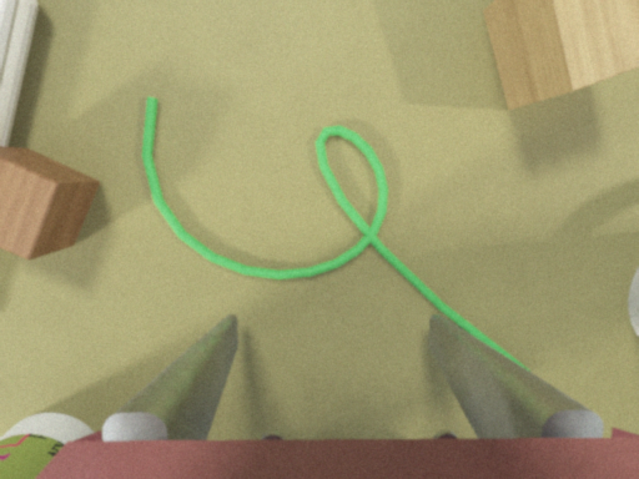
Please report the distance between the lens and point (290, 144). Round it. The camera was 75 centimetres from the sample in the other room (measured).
17 centimetres
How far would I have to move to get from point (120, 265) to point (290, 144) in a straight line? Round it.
9 centimetres
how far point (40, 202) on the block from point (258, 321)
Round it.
10 centimetres
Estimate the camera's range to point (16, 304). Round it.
17 centimetres
